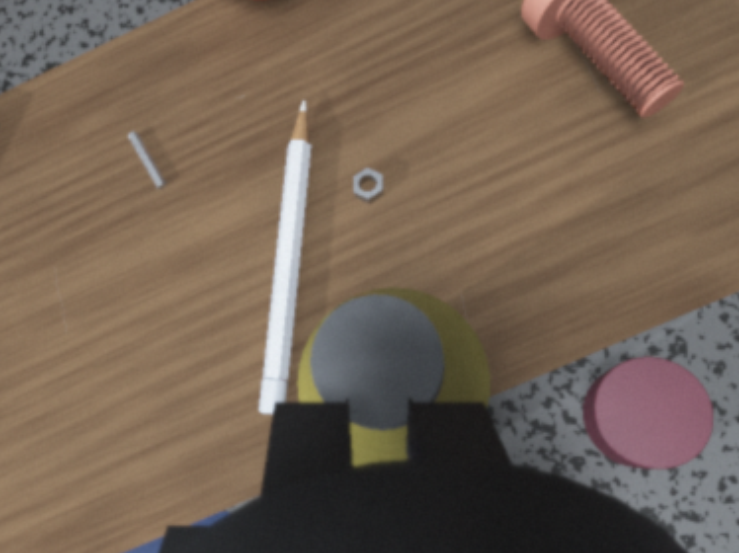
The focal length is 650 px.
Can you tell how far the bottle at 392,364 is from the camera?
0.145 m
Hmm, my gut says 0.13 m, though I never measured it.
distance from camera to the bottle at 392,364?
0.145 m
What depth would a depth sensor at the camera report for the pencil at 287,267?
0.282 m
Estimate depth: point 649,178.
0.284 m
